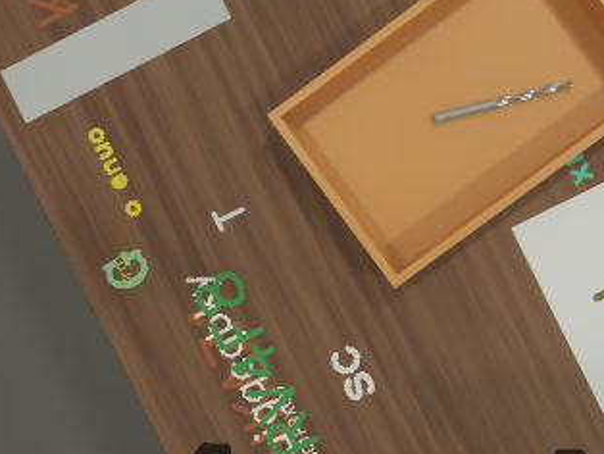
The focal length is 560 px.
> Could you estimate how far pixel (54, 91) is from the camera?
roughly 0.313 m
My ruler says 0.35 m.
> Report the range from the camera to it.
0.35 m
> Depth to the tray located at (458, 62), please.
roughly 0.297 m
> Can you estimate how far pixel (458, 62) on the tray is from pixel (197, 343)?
roughly 0.22 m
